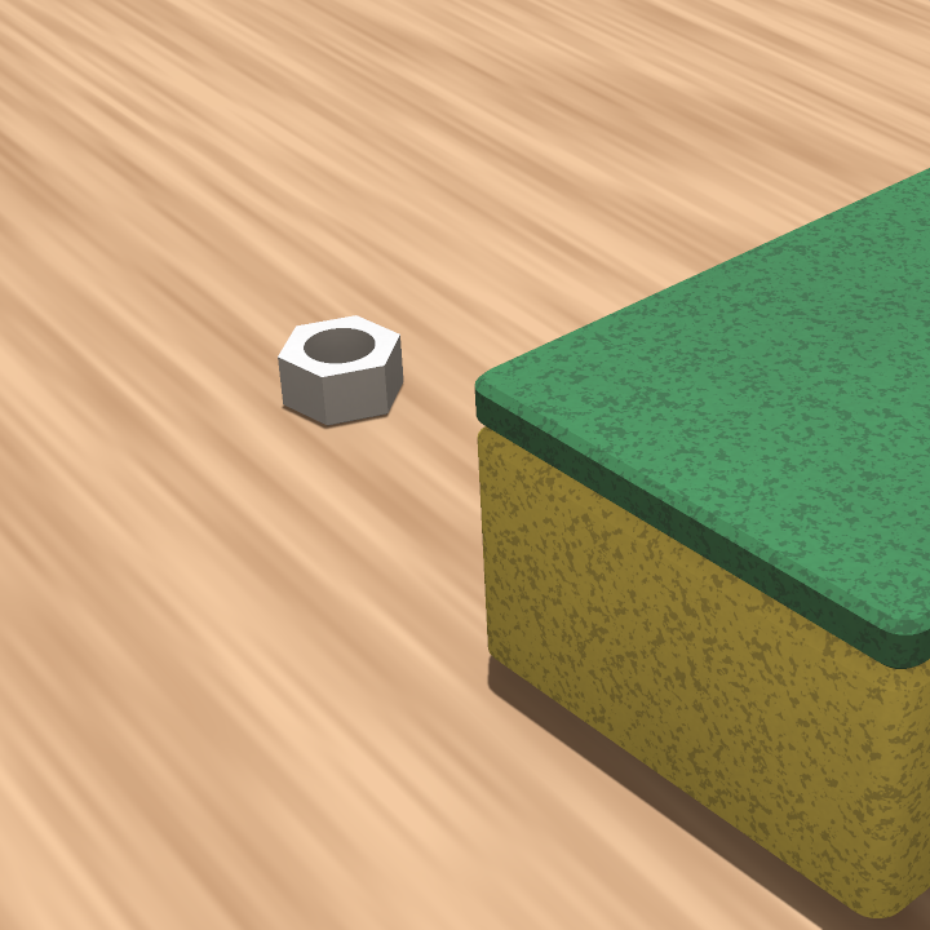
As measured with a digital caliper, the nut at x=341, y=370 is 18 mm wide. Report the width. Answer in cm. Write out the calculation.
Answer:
True size ≈ 1.8 cm (as stated)
No estimate is needed, so the answer is 1.8 cm.
